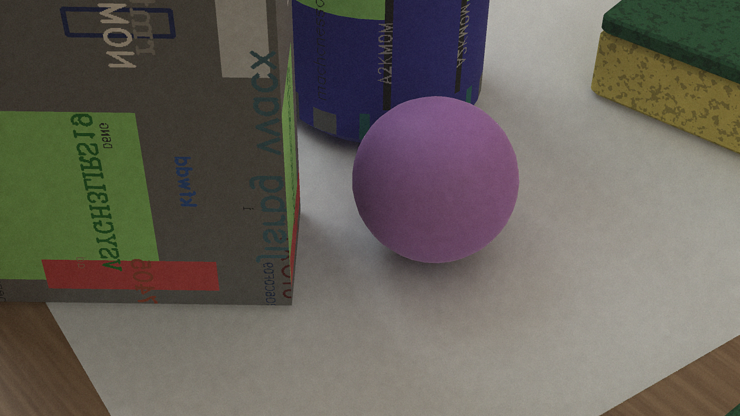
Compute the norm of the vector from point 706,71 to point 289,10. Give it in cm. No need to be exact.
Roughly 14 cm
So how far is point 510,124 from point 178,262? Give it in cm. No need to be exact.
Roughly 13 cm
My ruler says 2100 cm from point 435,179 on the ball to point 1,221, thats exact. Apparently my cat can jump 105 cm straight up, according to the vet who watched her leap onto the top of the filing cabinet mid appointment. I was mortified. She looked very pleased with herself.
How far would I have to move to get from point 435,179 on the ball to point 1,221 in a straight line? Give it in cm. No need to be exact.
2100 cm can't be right. It looks like about 11 cm.
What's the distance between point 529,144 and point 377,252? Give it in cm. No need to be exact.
Roughly 7 cm
